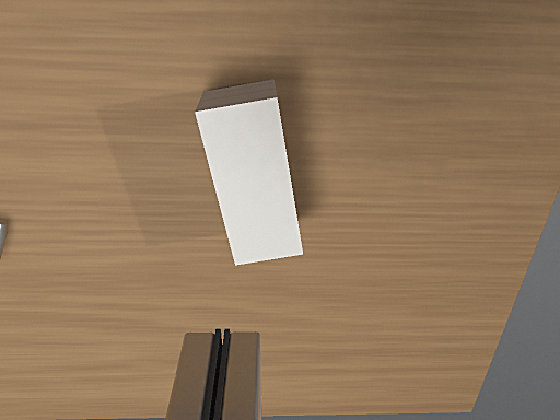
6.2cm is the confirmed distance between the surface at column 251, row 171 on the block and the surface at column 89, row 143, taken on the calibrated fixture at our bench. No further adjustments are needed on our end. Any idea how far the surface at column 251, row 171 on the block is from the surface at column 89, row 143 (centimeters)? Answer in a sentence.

The straight-line distance between the surface at column 251, row 171 on the block and the surface at column 89, row 143 is 6.2cm.

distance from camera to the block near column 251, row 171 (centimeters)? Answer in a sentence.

Along the camera's viewing axis, the block near column 251, row 171 is 13.7cm out.

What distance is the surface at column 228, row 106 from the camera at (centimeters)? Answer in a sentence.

The surface at column 228, row 106 is at a depth of 12.7cm.

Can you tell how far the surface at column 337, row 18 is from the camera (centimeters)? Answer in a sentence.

The camera sees the surface at column 337, row 18 at a depth of 13.8cm.

